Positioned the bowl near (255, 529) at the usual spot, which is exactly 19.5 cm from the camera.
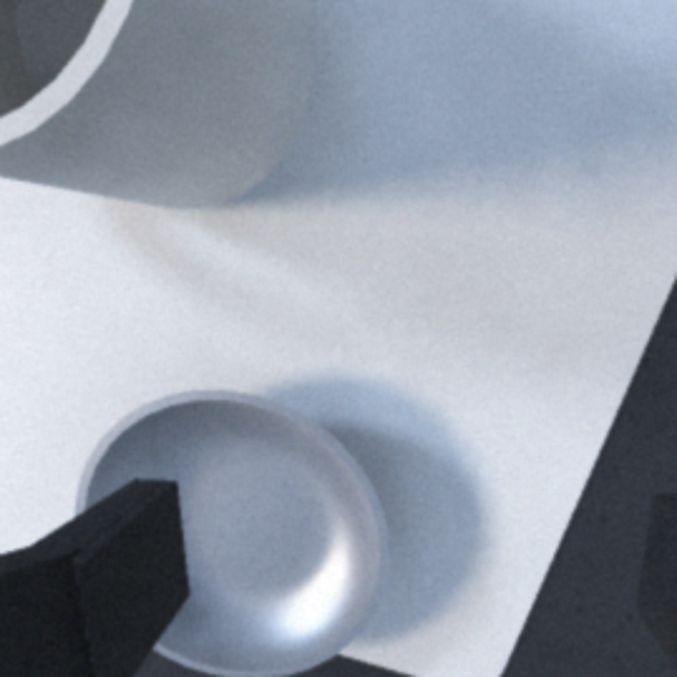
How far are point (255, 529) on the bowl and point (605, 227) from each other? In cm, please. 14.1
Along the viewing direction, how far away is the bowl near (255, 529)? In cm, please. 19.5
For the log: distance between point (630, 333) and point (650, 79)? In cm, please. 6.4
